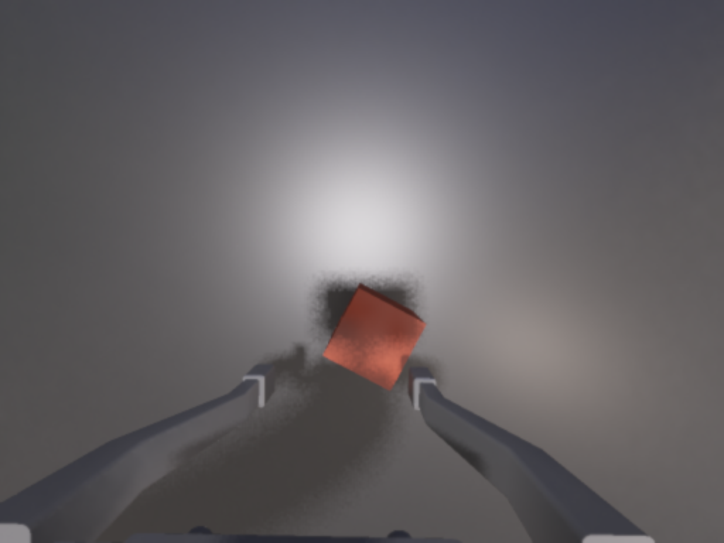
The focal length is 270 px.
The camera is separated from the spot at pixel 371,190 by 23 centimeters.
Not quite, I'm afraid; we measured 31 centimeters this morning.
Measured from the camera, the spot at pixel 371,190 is 31 centimeters away.
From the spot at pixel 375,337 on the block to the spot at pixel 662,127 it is 41 centimeters.
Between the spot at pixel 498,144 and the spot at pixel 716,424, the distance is 42 centimeters.
